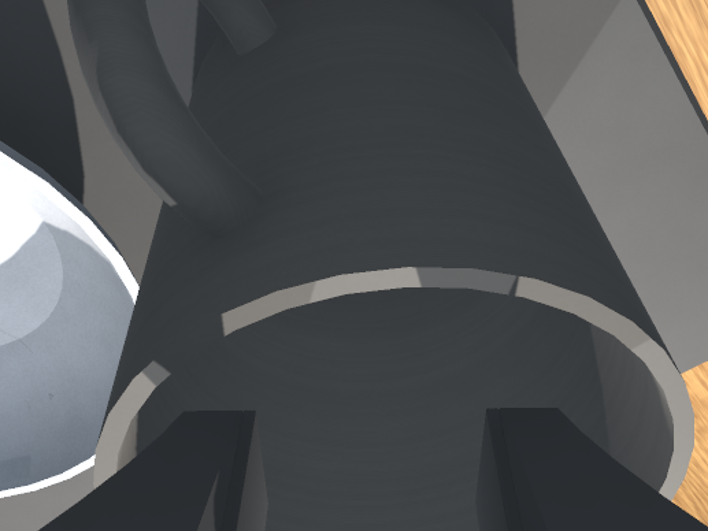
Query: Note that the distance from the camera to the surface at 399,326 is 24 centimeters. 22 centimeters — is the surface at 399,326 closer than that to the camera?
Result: No
